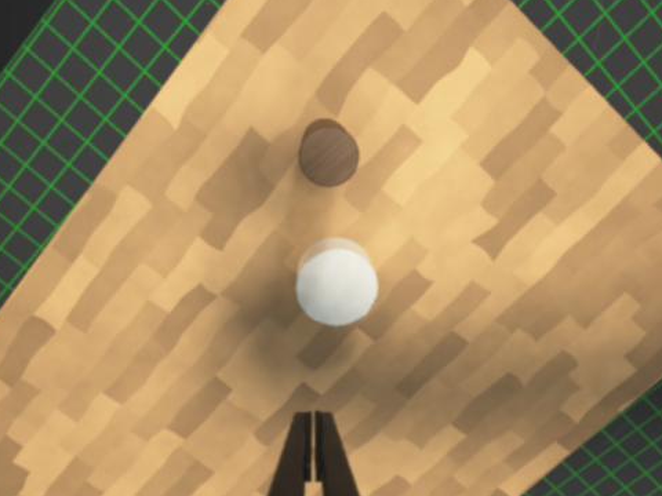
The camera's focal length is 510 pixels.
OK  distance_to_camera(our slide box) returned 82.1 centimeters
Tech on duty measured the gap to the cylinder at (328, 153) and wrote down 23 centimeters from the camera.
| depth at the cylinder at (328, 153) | 23 centimeters |
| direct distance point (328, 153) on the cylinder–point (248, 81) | 10 centimeters |
